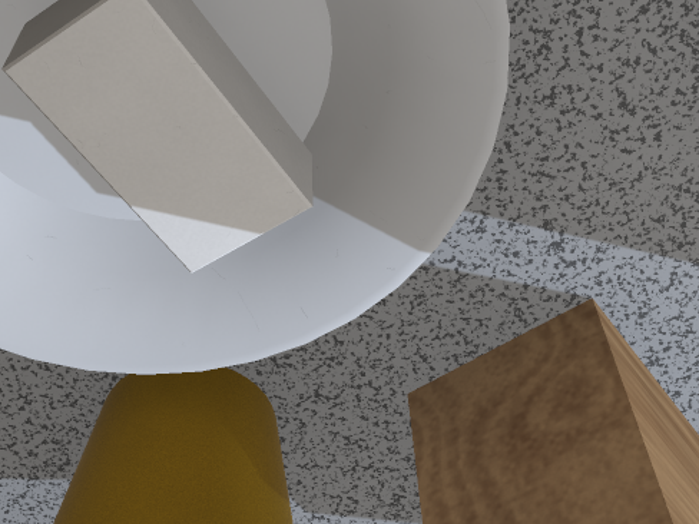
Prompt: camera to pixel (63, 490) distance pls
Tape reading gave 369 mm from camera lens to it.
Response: 369 mm

